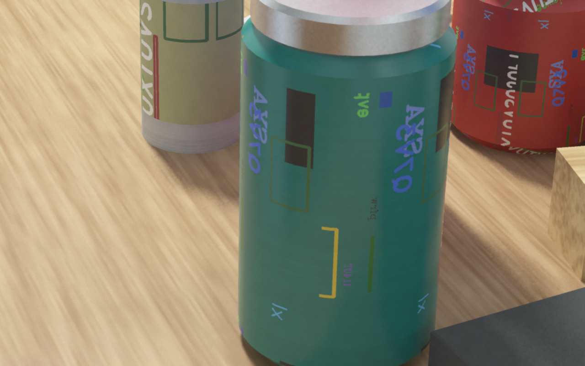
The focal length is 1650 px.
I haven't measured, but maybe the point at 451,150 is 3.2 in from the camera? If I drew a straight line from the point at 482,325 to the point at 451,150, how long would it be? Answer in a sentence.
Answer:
I'd say 7.4 in.
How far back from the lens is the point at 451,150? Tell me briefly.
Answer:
31 in, roughly.
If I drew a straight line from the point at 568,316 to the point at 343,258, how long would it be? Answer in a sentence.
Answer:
The distance is about 3.8 in.
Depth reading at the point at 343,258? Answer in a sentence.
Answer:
The camera is 23 in from the point at 343,258.
